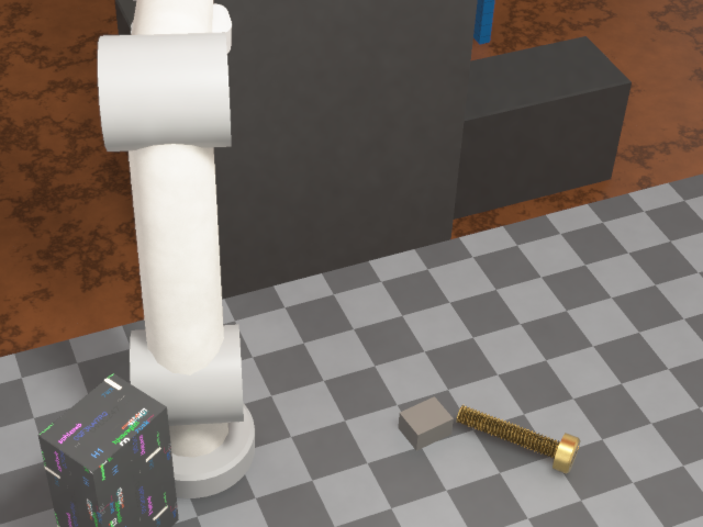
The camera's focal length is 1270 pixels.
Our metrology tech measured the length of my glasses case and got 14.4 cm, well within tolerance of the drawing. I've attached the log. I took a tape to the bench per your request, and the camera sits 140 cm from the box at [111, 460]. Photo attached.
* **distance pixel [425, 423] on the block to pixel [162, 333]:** 39.5 cm
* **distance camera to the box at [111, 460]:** 140 cm
